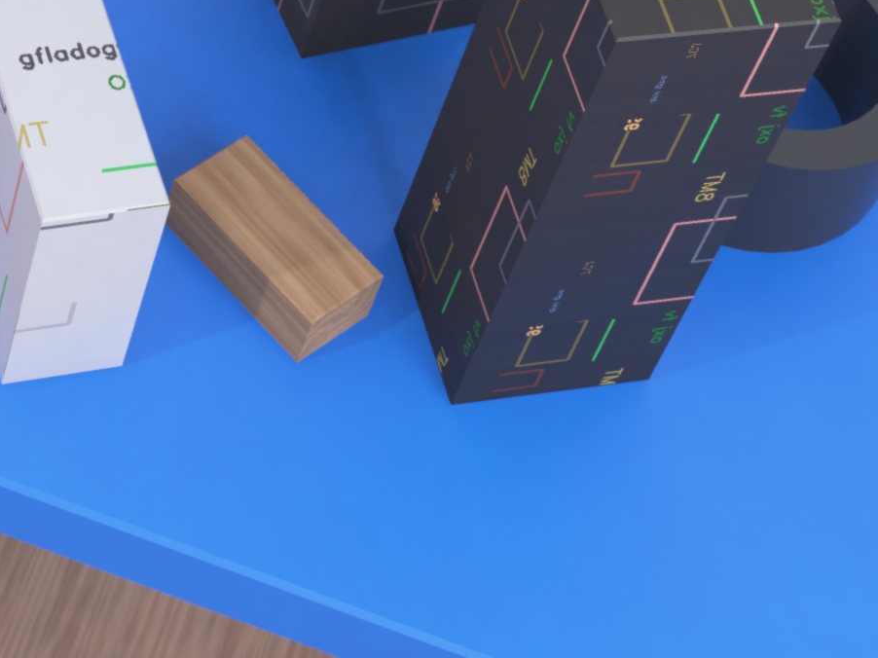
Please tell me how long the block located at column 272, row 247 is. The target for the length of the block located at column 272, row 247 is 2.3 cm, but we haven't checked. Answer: The span of the block located at column 272, row 247 along its longest direction is 7 cm.
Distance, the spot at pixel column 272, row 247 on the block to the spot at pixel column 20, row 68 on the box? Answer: Between the spot at pixel column 272, row 247 on the block and the spot at pixel column 20, row 68 on the box, the distance is 10.9 cm.
